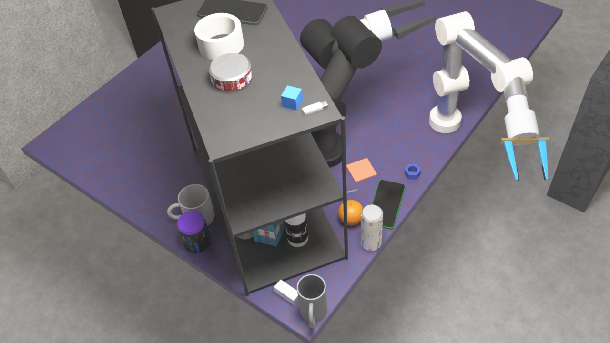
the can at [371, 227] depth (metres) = 1.53
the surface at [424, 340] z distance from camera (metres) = 2.34
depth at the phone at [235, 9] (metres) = 1.44
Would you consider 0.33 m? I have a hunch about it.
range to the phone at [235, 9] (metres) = 1.44
